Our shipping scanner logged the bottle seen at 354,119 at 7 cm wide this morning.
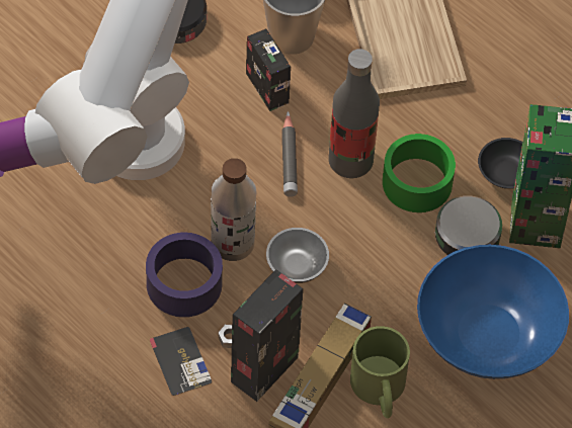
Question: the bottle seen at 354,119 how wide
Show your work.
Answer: Real size ≈ 7.0 cm (from the question)
There's nothing to calculate: the width is 7.0 cm.
